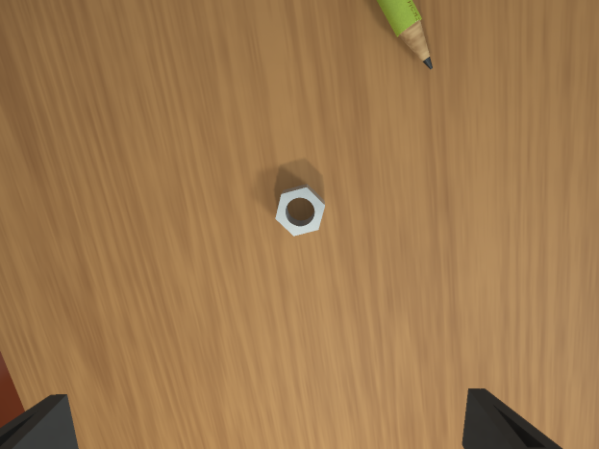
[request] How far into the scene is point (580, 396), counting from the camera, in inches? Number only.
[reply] 11.9
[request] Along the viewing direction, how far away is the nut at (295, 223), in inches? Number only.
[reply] 10.3
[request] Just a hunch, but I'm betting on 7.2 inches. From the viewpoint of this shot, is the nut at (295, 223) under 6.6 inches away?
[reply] No
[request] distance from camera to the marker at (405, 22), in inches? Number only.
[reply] 8.7
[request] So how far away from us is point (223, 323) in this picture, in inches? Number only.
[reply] 11.8
